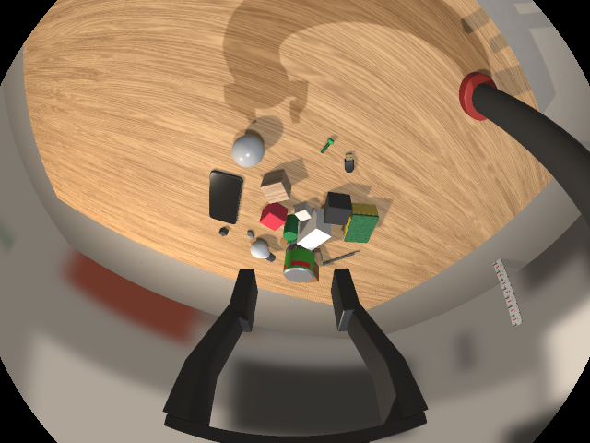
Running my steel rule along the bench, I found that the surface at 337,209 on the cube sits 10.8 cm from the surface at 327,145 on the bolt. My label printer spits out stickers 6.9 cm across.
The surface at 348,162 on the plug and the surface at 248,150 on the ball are 15.6 cm apart.
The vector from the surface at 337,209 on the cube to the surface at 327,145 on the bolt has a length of 10.8 cm.
